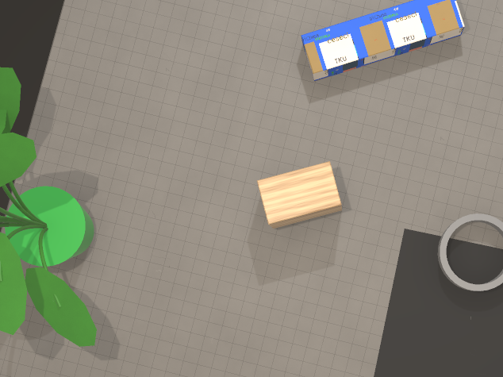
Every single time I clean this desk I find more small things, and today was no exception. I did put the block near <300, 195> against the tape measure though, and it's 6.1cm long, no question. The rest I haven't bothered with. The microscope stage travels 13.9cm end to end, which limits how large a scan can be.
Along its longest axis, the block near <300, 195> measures 6.1cm.
